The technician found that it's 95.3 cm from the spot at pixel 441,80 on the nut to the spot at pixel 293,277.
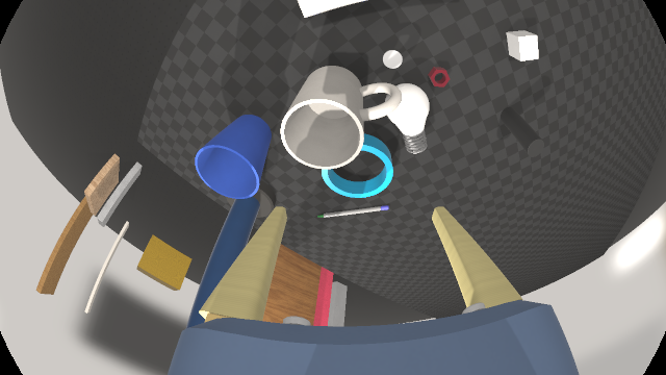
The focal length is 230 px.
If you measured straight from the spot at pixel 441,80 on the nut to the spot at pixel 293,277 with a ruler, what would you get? 95.3 cm
